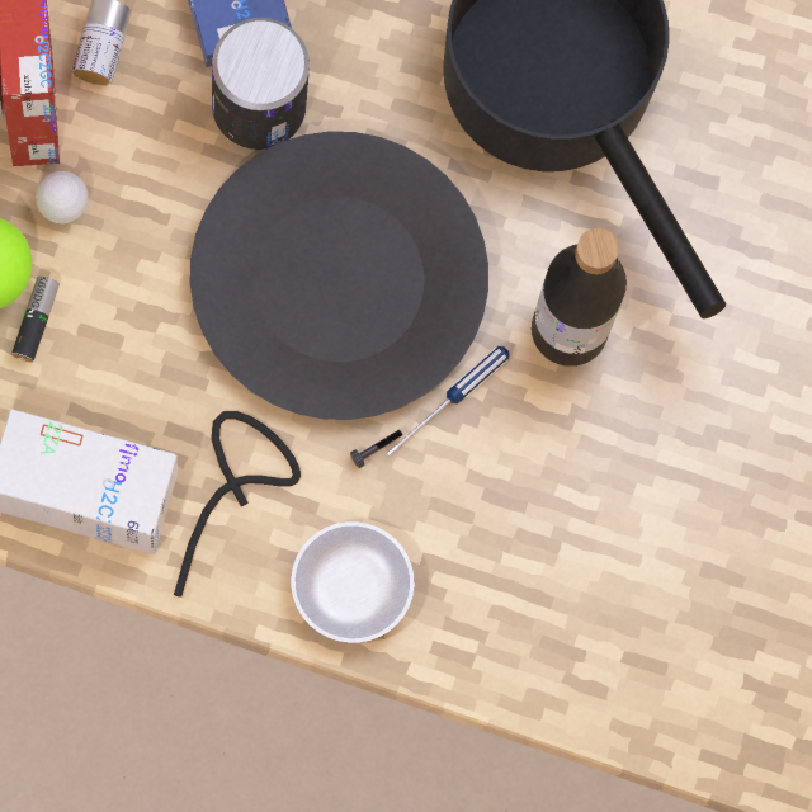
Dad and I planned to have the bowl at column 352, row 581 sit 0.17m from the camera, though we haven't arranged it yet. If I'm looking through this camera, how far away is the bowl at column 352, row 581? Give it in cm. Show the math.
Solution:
Real span ≈ 9.2 cm
Edge pixels: (292, 581), (412, 581)
Apparent span = 412 - 292 = 120 px
Focal length ≈ 4120 px
Depth = focal length × real span / apparent span = 4120 × 9.2 / 120 = 315.9 cm
